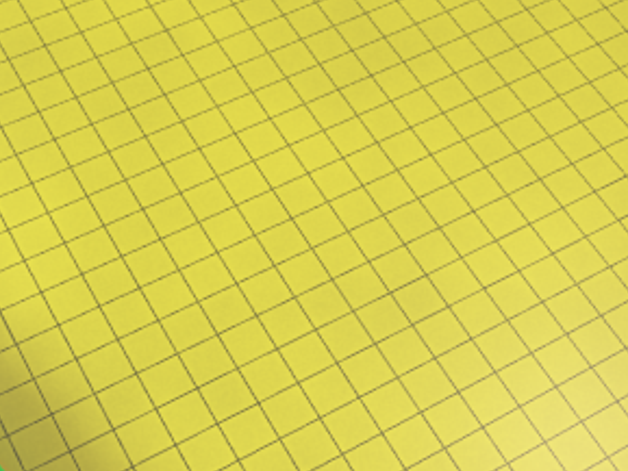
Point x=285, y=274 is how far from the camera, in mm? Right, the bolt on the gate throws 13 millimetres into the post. 271 millimetres.
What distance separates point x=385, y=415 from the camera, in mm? 252 millimetres.
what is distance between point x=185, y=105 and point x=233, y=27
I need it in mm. 27 millimetres.
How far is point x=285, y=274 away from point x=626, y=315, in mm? 76 millimetres.
